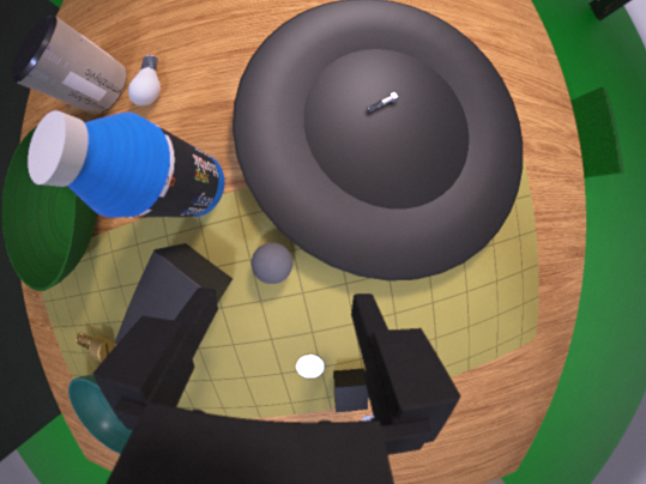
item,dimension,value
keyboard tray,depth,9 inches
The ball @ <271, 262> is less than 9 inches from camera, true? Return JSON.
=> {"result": true}
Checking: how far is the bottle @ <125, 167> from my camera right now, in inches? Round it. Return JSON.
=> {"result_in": 4}
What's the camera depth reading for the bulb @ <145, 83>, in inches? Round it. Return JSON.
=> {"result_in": 7}
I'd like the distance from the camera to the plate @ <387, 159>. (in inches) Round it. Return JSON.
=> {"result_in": 8}
